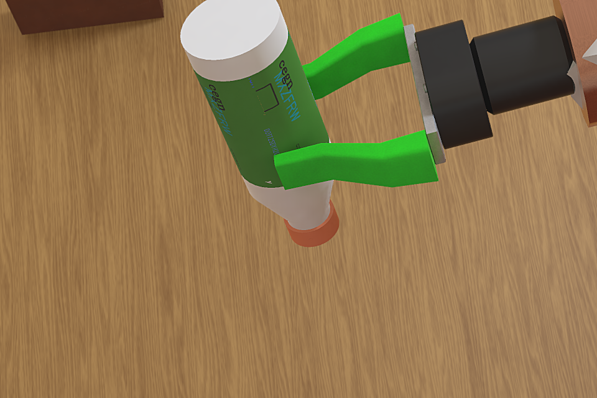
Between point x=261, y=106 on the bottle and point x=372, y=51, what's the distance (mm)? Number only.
95

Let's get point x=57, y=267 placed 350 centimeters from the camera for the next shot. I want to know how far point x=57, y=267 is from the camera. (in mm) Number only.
1932

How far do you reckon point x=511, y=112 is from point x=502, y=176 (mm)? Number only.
93

